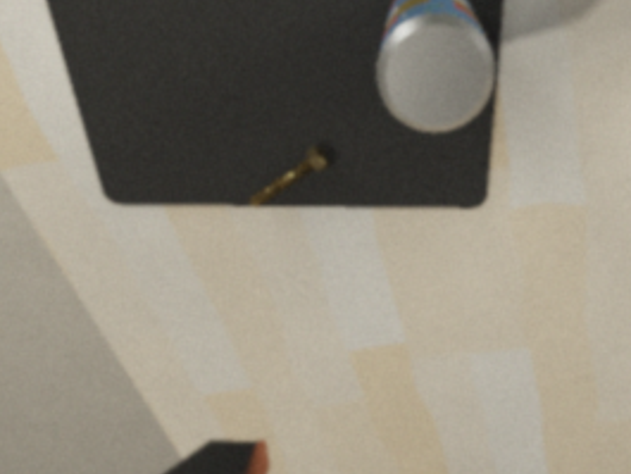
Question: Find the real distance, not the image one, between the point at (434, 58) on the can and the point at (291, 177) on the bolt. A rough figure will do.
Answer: 0.19 metres

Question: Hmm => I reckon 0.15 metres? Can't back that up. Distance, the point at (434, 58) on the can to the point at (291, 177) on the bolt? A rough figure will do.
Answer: 0.19 metres

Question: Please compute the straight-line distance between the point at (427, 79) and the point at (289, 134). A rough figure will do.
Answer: 0.18 metres

